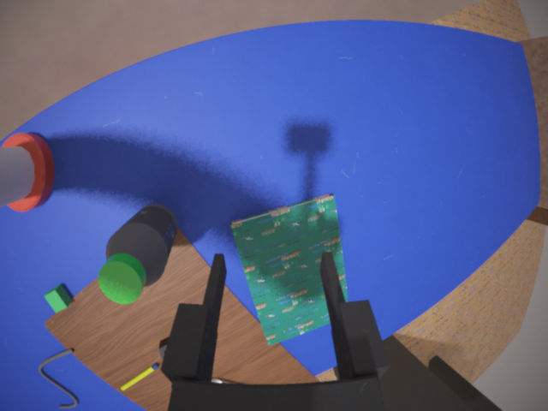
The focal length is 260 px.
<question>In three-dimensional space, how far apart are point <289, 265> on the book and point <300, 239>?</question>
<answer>Approx. 3.3 centimeters.</answer>
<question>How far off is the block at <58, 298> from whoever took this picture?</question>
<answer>Approx. 22 centimeters.</answer>
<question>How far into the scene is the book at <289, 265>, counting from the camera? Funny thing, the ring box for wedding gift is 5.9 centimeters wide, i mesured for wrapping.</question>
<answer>Approx. 29 centimeters.</answer>
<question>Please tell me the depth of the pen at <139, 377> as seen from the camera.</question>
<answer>Approx. 27.8 centimeters.</answer>
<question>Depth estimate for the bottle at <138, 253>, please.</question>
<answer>Approx. 15.1 centimeters.</answer>
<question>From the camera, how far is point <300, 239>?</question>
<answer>Approx. 28.7 centimeters.</answer>
